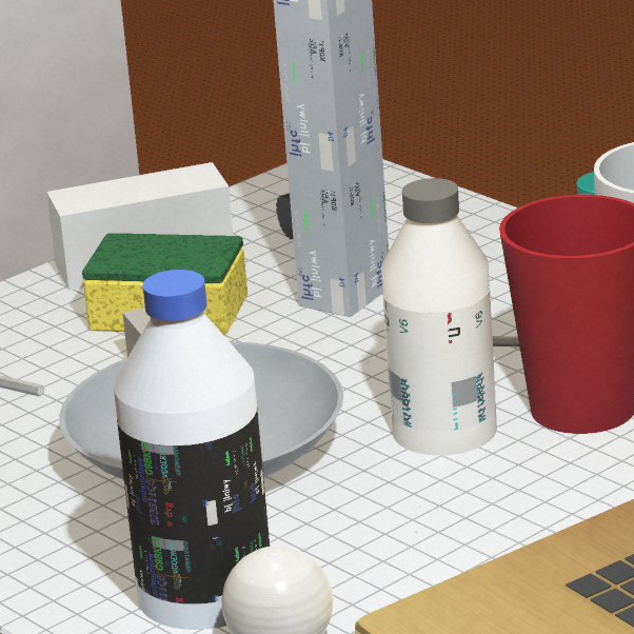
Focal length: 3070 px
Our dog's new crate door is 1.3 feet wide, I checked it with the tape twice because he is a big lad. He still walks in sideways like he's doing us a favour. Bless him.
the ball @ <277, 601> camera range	5 feet
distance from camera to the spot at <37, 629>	5 feet
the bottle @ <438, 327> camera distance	5 feet
